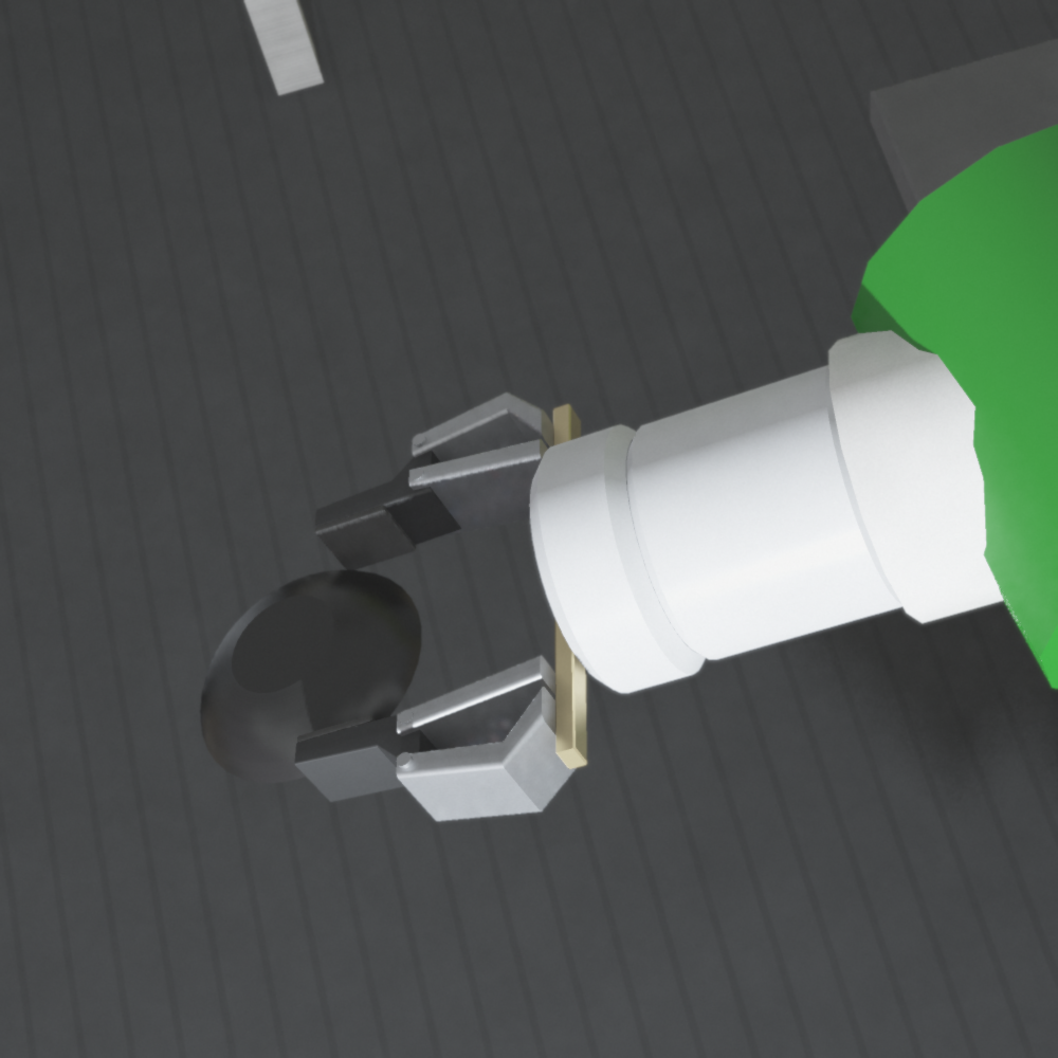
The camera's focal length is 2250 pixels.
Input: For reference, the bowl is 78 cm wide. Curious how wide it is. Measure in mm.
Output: That 78 cm doesn't fit this picture. I'd estimate 78 mm.
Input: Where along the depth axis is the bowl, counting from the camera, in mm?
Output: ~684 mm
